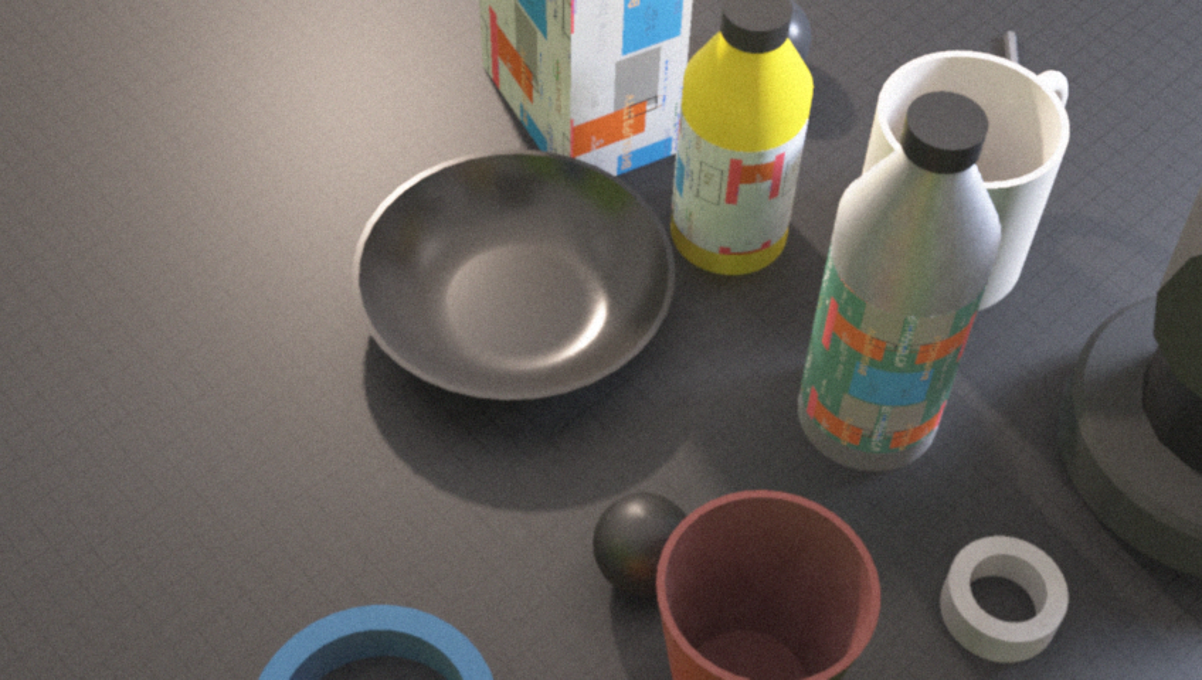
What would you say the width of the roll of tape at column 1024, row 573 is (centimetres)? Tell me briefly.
Close to 4.8 cm.
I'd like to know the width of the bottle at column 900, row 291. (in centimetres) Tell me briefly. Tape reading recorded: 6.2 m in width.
I think there's been a mix-up: it looks like 6.2 cm, not 6.2 m.
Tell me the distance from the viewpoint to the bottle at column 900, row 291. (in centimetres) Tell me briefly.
Depth: 61.6 cm.
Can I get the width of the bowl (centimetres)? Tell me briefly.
My estimate is 14.9 cm.
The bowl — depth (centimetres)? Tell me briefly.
Maybe 77.6 cm.
